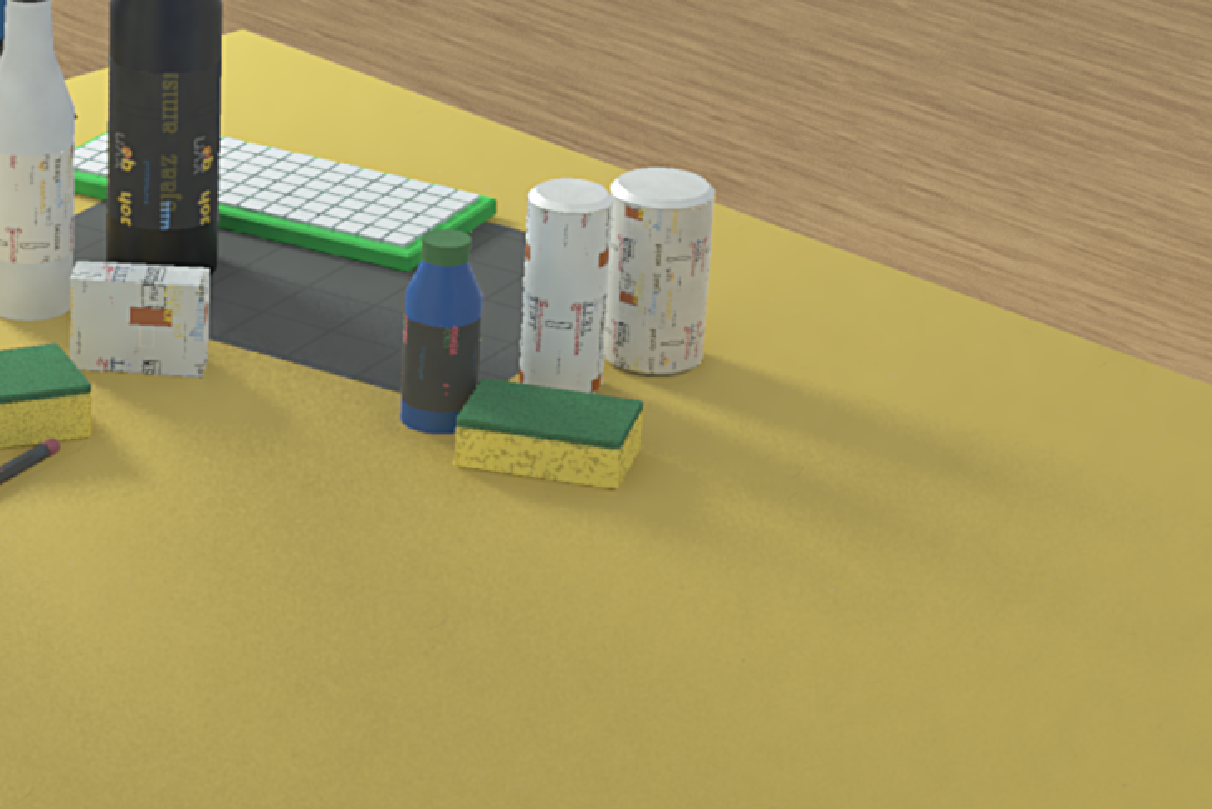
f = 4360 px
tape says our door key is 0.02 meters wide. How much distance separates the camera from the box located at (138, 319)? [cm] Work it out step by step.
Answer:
Actual size ≈ 8.7 cm
Opposite edges: (70, 315), (206, 323)
Size in the image = √((206 − 70)² + (323 − 315)²) = 136 px
Depth = focal length × actual size / size in the image = 4360 × 8.7 / 136 = 278.9 cm
